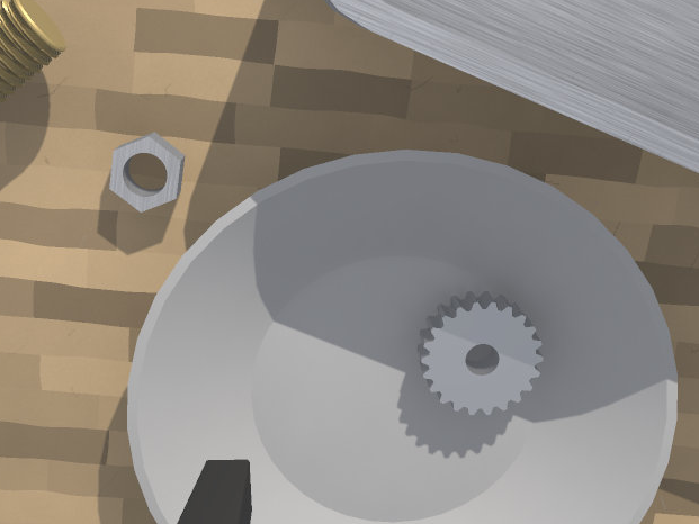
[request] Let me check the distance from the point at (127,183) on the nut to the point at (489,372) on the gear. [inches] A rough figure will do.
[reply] Estimated: 5 inches.
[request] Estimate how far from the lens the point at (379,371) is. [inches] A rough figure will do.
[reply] 11 inches.
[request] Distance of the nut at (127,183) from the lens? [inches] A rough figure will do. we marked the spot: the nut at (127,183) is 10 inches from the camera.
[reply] The answer is 10 inches.
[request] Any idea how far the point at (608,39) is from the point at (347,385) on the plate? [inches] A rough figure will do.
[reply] It comes to 5 inches.
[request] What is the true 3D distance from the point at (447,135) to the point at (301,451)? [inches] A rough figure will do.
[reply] I get 4 inches.
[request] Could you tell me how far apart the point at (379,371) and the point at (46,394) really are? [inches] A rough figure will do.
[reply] 4 inches
